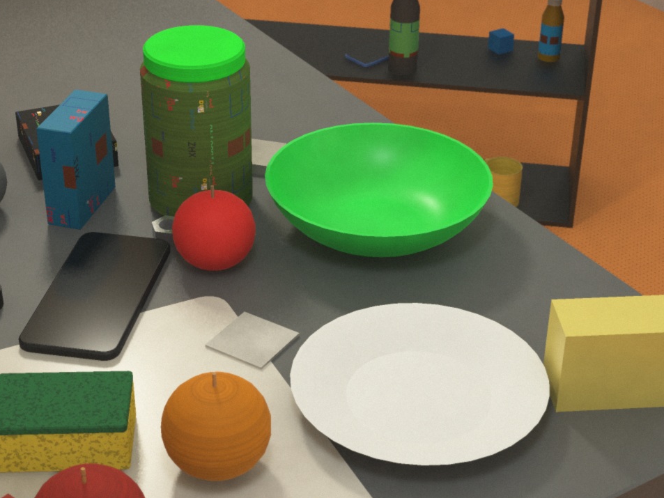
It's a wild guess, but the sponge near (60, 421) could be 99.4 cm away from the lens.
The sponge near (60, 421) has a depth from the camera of 86.1 cm.
